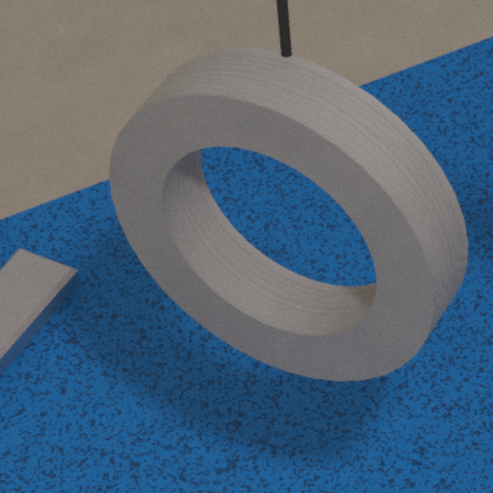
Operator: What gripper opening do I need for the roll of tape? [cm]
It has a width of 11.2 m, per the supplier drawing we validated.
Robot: Roughly 11.2 centimeters. The 11.2 m figure must have the wrong number or unit.
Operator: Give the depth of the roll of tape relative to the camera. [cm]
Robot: 65.5 centimeters
